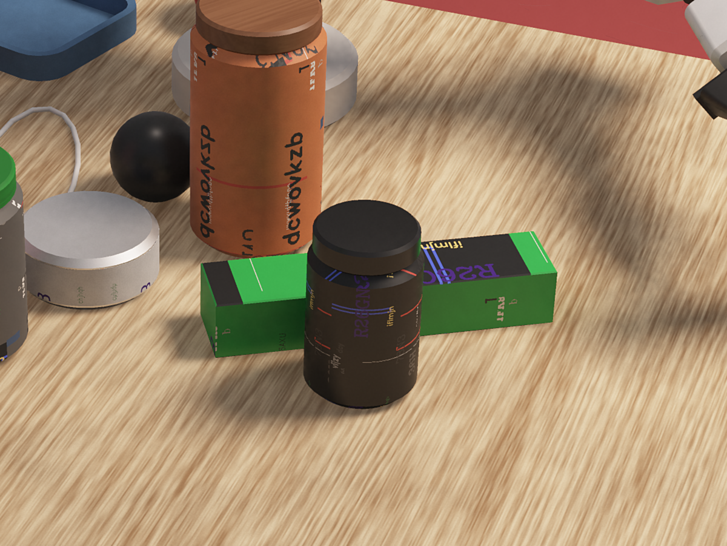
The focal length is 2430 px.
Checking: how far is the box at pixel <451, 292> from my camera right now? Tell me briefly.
The box at pixel <451, 292> sits 1.4 m from the camera.
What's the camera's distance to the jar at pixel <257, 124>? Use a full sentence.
Along the camera's viewing axis, the jar at pixel <257, 124> is 1.42 m out.
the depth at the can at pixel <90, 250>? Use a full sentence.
The scene depth at the can at pixel <90, 250> is 1.41 m.
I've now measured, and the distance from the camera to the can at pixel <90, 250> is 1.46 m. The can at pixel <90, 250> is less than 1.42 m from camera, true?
no
